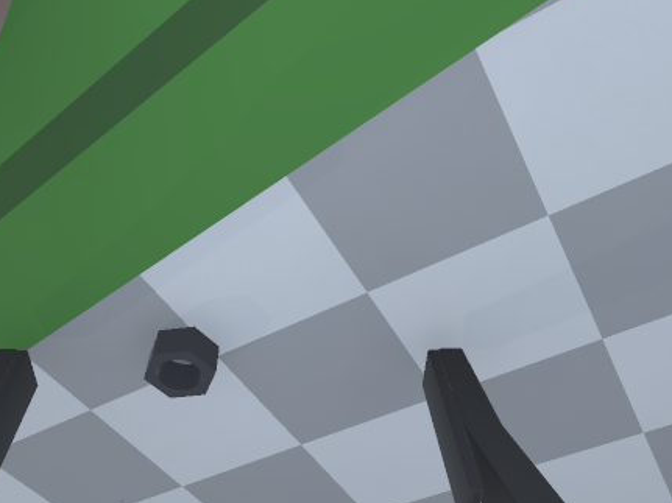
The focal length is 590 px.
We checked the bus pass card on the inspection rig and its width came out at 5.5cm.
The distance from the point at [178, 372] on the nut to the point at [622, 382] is 9cm.
